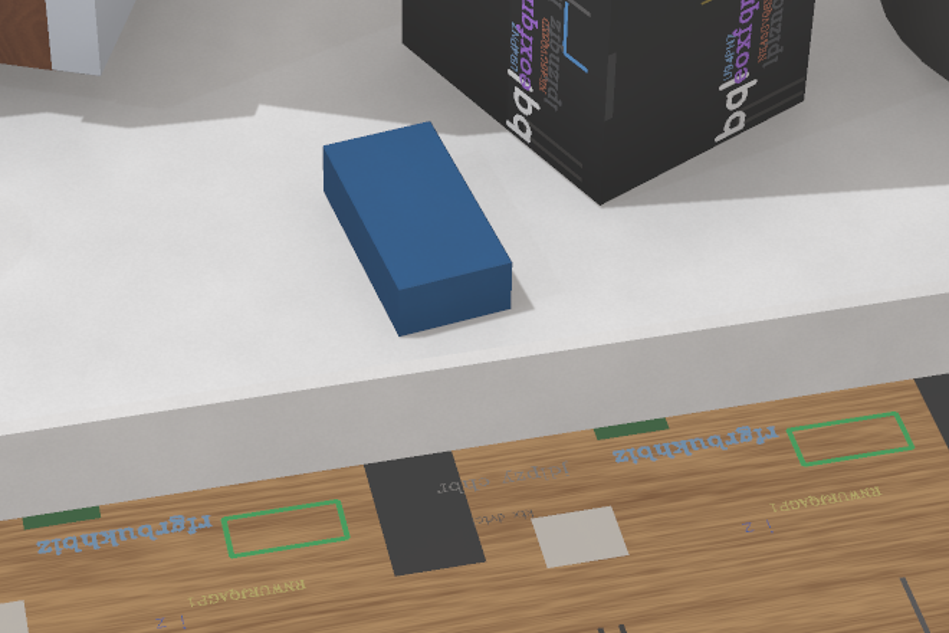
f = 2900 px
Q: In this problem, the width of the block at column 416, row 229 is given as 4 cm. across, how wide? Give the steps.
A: True span = 4.0 cm (from the question)
So the width is 4.0 cm.
